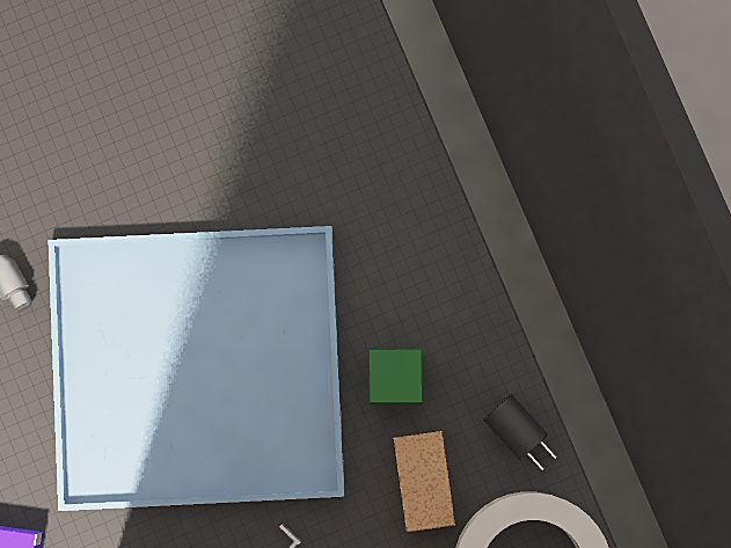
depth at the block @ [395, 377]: 46 in
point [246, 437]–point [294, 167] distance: 8 in
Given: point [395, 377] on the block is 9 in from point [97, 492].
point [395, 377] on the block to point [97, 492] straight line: 9 in
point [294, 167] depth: 46 in
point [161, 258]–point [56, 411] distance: 5 in
